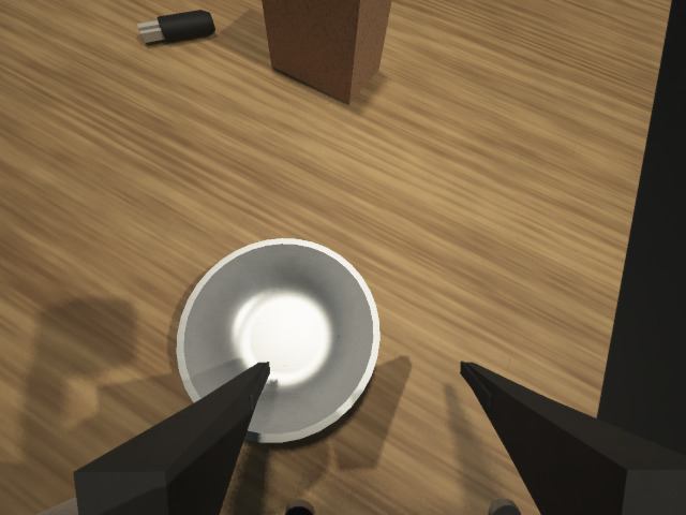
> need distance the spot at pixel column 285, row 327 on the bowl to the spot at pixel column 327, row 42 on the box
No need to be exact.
Around 0.18 meters.
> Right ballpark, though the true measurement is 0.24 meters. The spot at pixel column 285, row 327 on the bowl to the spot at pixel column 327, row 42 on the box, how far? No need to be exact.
It comes to 0.24 meters.
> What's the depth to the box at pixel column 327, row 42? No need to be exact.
It's 0.27 meters away.
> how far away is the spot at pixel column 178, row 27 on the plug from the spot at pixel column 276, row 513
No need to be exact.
0.42 meters
